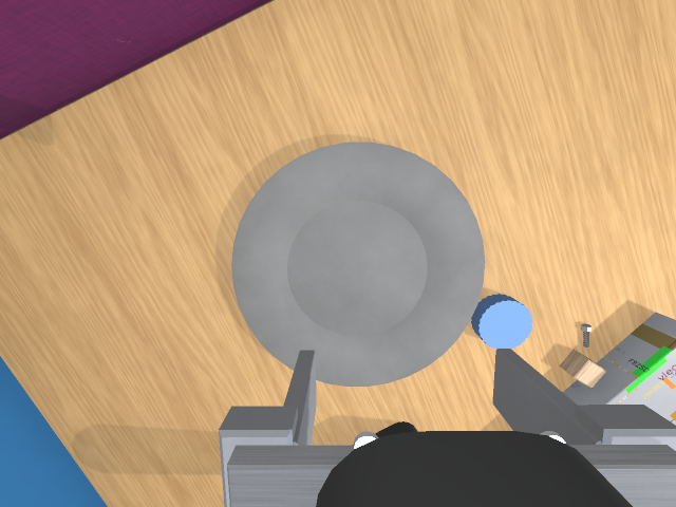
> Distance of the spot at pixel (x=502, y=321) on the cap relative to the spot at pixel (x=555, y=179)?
5.6 inches.
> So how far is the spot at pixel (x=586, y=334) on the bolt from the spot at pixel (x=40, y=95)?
21.8 inches.
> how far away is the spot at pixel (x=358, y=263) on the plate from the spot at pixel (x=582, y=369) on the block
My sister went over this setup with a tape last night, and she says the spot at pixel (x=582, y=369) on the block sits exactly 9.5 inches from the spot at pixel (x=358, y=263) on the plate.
9.5 inches.
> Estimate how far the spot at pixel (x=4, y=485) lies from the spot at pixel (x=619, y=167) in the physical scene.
25.4 inches.
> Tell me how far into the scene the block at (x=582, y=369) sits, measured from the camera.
12 inches.
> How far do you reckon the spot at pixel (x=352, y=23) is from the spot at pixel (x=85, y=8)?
7.5 inches.
